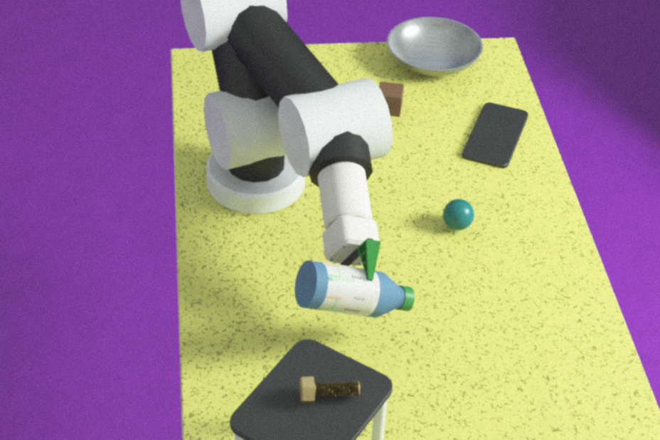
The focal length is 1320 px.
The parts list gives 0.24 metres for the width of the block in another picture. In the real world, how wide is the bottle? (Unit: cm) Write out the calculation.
Depth ≈ 154.3 cm
Opposite edges: (351, 314), (358, 268)
Apparent span = √((358 − 351)² + (314 − 268)²) = 47 px
Actual span = depth × apparent span / focal length = 154.3 × 47 / 1320 = 5.5 cm
